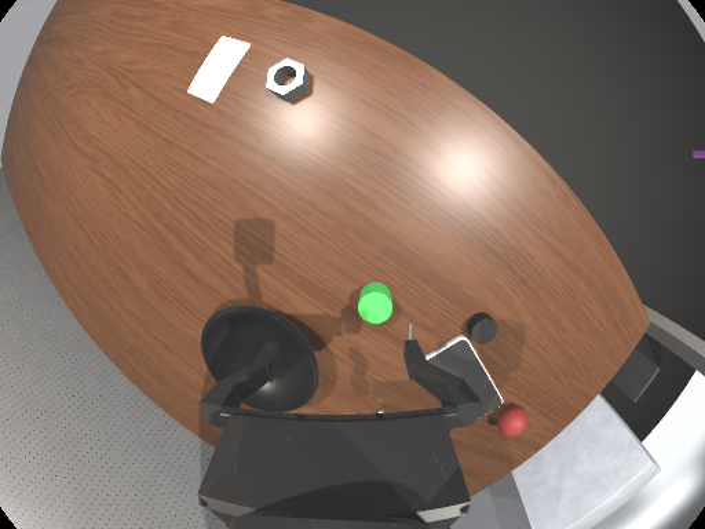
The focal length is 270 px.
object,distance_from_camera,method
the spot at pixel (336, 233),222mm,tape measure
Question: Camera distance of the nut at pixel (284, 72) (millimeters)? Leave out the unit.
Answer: 183

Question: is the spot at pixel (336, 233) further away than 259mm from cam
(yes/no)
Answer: no

